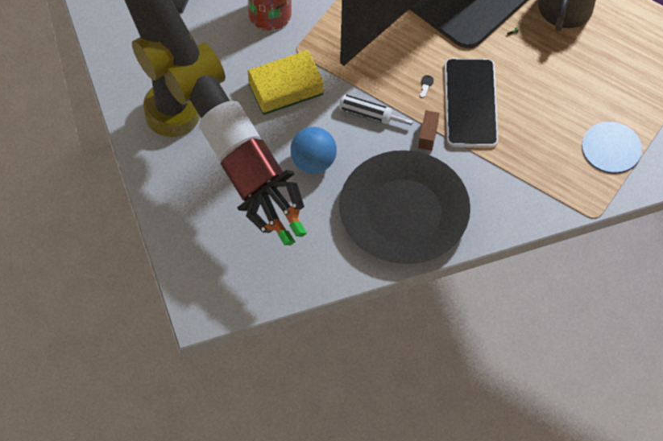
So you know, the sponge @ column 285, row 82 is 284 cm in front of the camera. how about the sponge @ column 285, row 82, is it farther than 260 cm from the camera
Yes

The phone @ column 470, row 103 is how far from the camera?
It's 286 cm away.

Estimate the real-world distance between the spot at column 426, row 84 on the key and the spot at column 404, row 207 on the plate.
Straight line: 26 cm.

